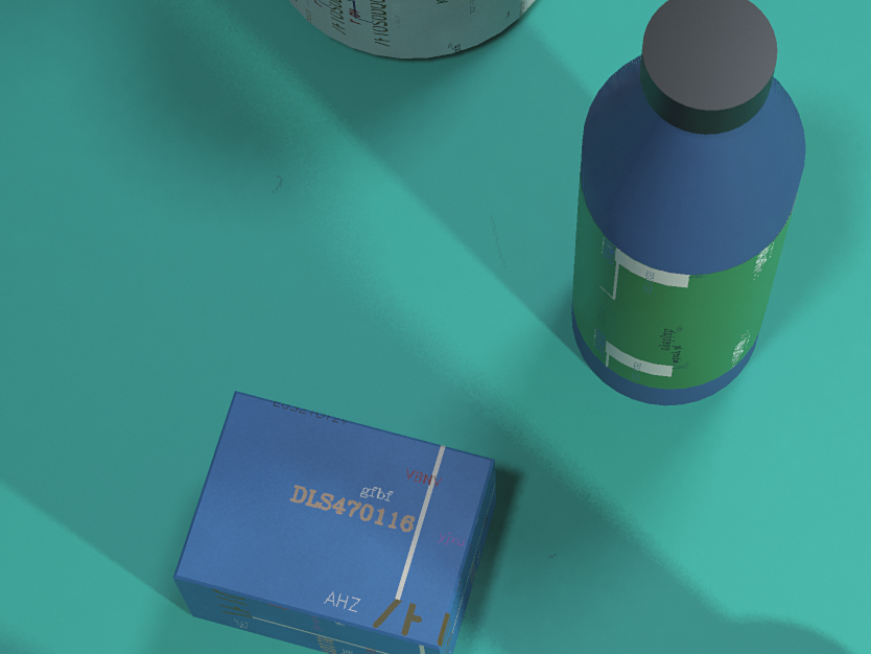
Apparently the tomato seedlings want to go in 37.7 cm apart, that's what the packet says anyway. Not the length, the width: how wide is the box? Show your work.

Distance ~ 66.7 cm
Edges: (200, 498), (476, 574)
Apparent size = sqrt((476 - 200)**2 + (574 - 498)**2) = 286 px
Focal length ~ 2540 px
True size = distance * apparent size / focal length = 66.7 * 286 / 2540 = 7.5 cm
